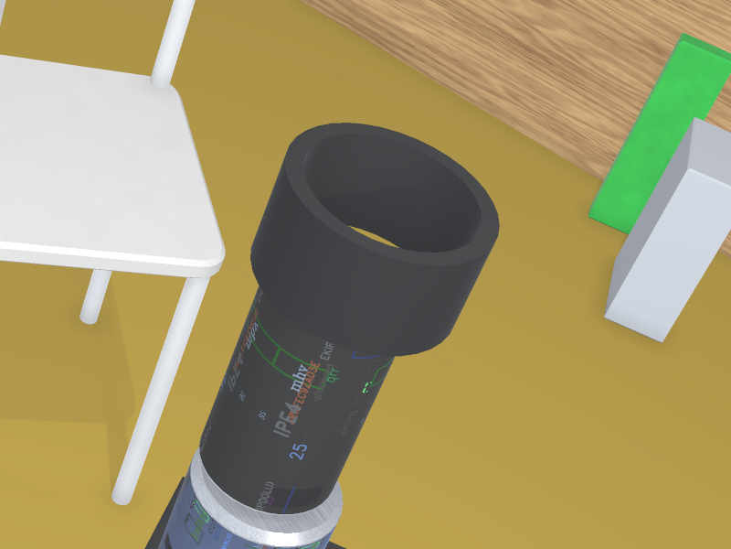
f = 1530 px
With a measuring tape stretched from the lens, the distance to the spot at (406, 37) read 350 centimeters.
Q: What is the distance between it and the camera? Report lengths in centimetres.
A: 350 centimeters
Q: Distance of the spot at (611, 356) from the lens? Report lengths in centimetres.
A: 290.5 centimeters
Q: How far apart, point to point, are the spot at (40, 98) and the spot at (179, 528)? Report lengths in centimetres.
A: 146.4 centimeters
